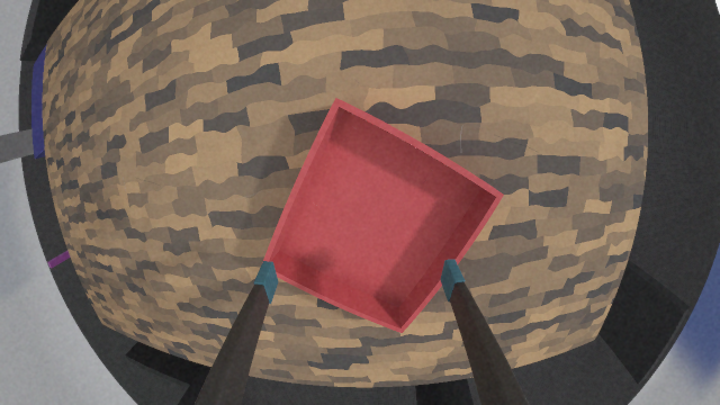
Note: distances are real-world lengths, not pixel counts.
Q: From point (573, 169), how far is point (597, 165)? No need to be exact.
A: Approx. 3 cm
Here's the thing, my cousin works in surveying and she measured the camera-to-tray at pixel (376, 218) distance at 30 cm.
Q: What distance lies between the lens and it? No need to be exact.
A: 30 cm
